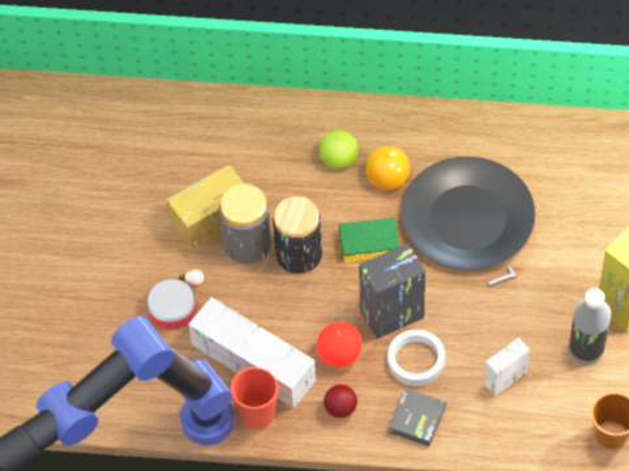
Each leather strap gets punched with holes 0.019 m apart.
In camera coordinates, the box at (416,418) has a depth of 3.7 m.
